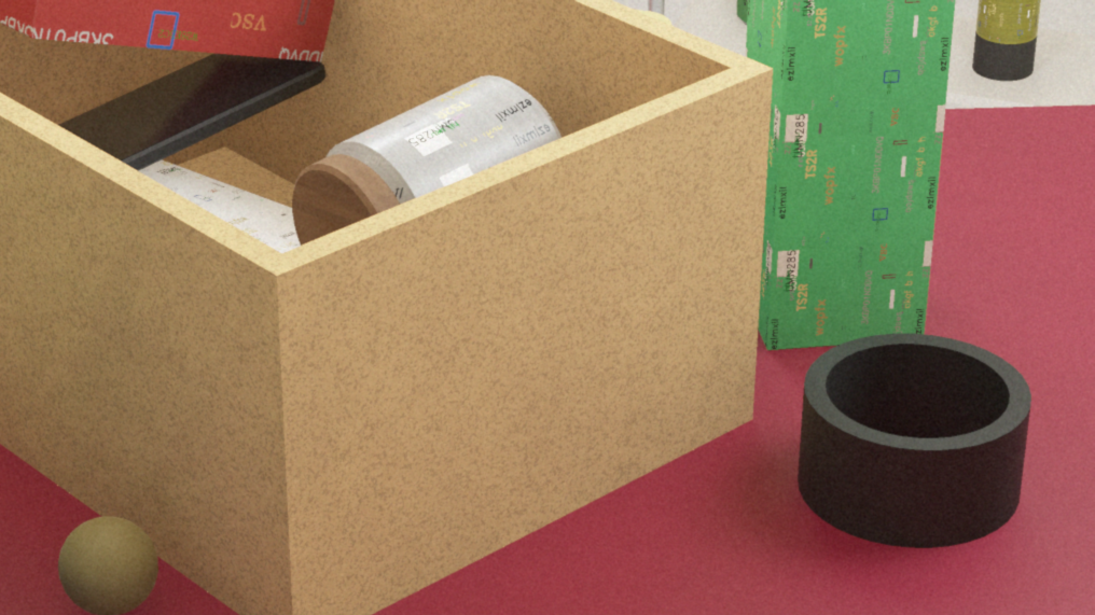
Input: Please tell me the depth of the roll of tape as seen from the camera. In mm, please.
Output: 1147 mm
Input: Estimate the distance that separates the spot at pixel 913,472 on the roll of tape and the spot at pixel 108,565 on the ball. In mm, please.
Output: 327 mm
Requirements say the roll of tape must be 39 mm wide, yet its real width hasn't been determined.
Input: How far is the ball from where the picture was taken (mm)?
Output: 1110 mm
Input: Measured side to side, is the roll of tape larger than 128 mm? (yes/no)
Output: No
